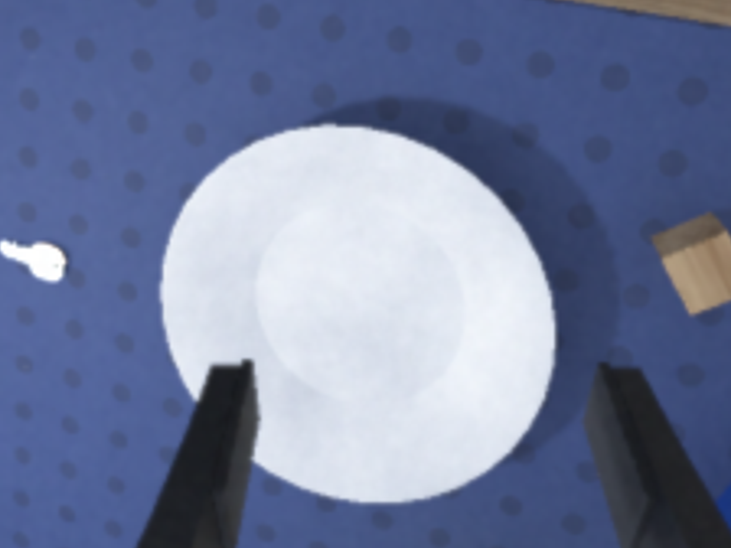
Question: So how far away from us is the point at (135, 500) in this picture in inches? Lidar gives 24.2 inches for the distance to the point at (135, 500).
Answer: 24.2 inches.

